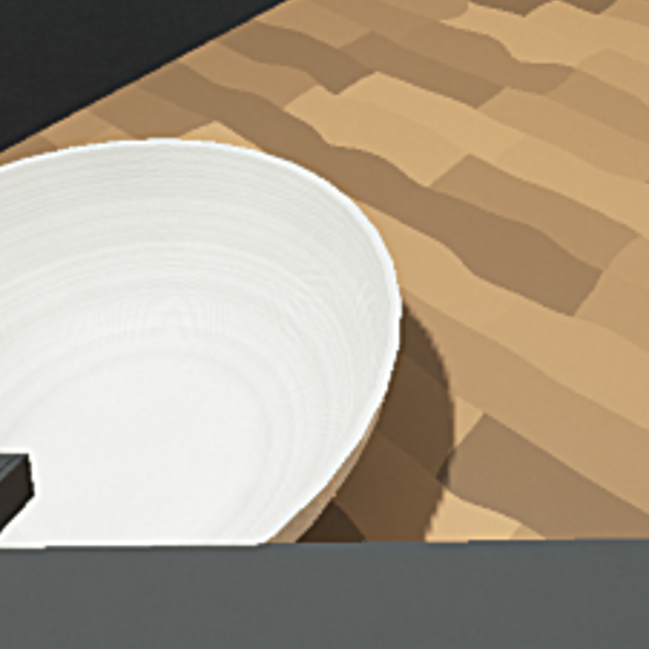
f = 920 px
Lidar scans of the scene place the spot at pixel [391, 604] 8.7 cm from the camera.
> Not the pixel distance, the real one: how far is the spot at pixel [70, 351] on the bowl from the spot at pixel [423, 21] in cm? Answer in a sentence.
From the spot at pixel [70, 351] on the bowl to the spot at pixel [423, 21] it is 38.7 cm.
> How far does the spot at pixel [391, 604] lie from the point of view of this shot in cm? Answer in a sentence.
Measured from the camera, the spot at pixel [391, 604] is 8.7 cm away.
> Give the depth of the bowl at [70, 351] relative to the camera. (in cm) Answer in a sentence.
The bowl at [70, 351] has a depth from the camera of 48.9 cm.
